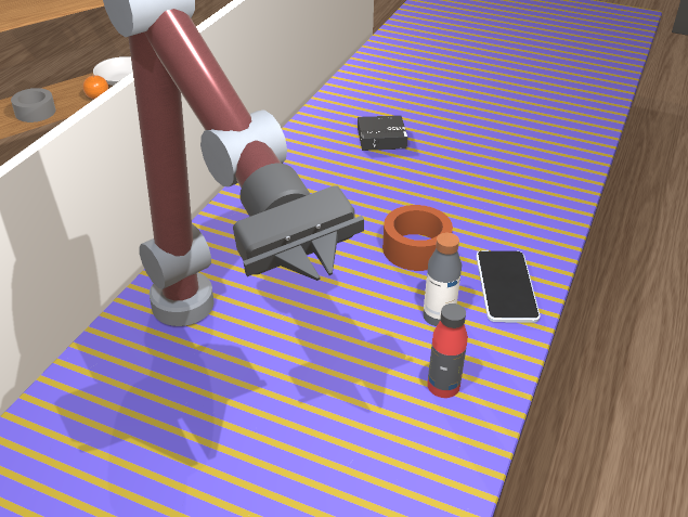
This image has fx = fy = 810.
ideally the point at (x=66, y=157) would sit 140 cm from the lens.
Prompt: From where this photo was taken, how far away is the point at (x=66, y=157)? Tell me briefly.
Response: The depth is 126.6 cm.

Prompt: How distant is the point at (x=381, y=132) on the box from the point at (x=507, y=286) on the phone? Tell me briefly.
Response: It's about 44.1 cm.

